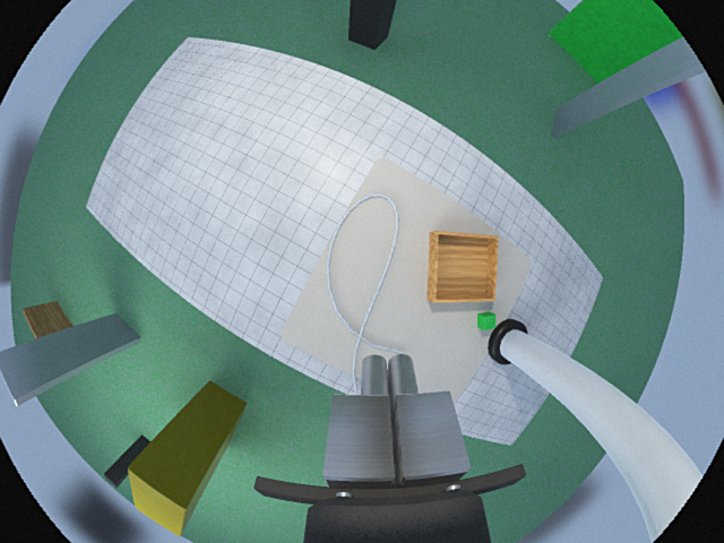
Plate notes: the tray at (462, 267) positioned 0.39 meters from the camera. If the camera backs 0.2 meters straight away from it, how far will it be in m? 0.59
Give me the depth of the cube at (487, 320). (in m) 0.378
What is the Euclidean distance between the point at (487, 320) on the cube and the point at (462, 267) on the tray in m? 0.101
